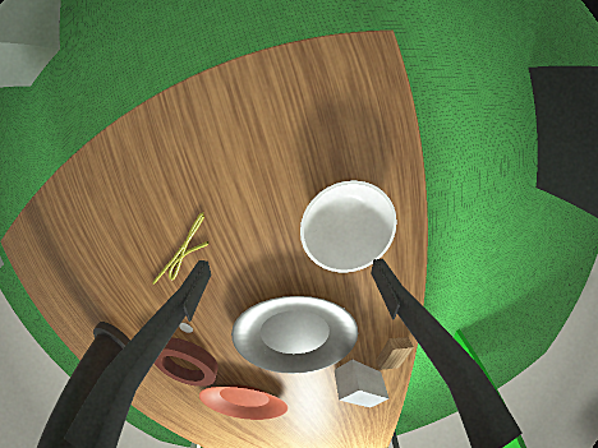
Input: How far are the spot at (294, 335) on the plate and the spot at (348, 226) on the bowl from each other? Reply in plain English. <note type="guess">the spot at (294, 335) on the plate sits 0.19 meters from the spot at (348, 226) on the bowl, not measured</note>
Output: About 0.162 meters.
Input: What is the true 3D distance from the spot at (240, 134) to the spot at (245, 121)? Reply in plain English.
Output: Straight line: 0.012 meters.
